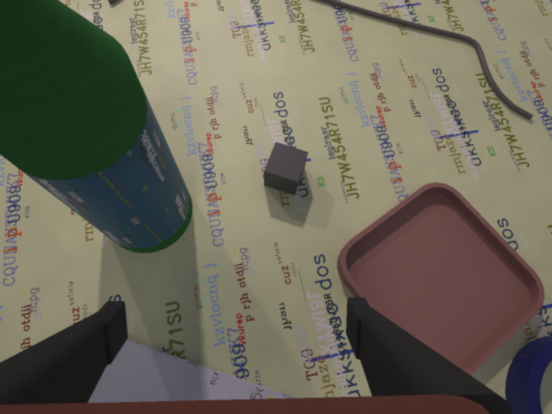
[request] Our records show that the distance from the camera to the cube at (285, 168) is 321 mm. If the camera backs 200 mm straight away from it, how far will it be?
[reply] That would be 521 mm.
